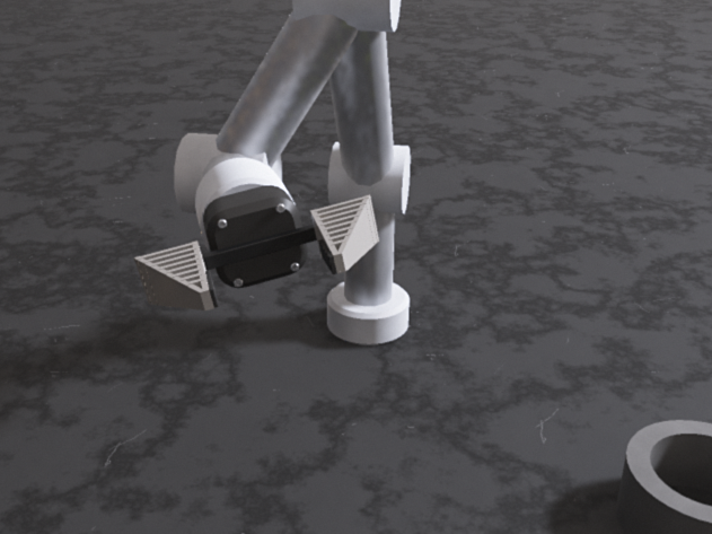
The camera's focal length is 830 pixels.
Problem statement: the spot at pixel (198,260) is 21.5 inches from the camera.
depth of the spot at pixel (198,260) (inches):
21.5
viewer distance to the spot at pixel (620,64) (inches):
89.2
